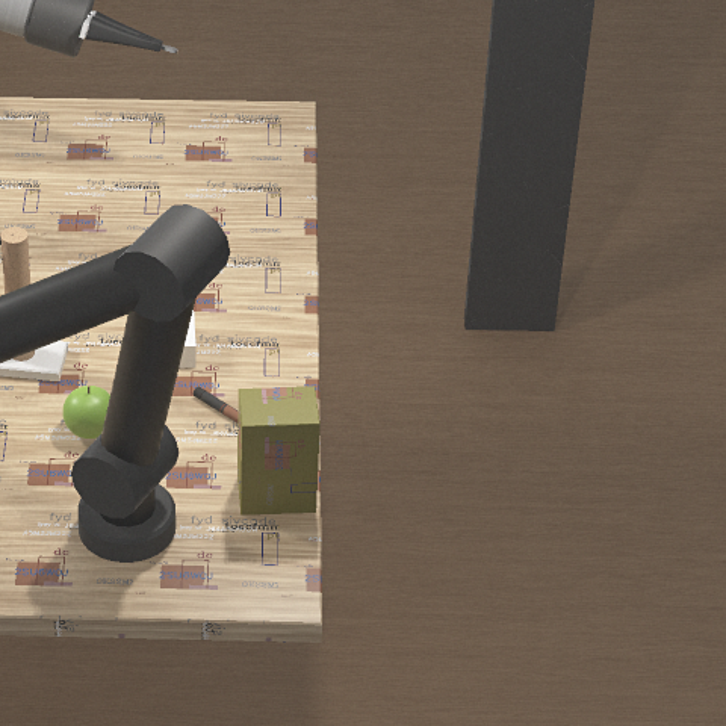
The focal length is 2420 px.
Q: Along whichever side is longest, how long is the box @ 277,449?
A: 0.14 meters
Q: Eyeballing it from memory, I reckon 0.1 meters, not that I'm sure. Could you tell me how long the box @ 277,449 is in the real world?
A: 0.14 meters
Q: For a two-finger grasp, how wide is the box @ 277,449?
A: 0.08 meters
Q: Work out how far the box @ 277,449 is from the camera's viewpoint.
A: 2.53 meters
